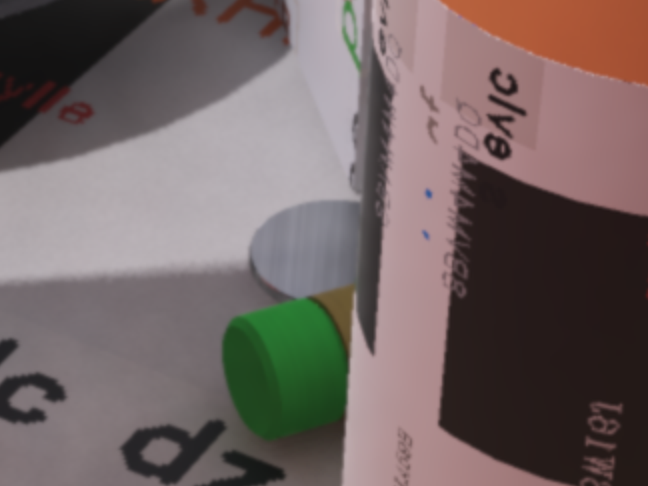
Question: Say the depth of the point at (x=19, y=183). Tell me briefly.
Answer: 16.4 inches.

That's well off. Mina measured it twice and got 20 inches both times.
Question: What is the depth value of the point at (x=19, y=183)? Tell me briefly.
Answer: Based on your figure, 20 inches.

